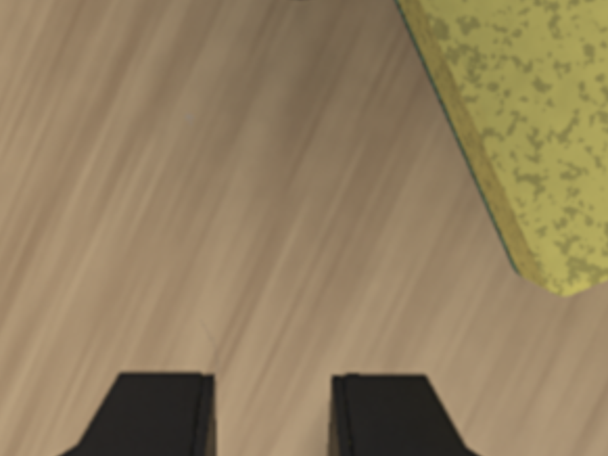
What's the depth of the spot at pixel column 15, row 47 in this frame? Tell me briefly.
The spot at pixel column 15, row 47 sits about 193 mm away.
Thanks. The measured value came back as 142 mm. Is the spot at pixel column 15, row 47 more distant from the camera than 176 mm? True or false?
False.
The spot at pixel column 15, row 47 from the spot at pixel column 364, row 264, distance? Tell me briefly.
Straight line: 75 mm.
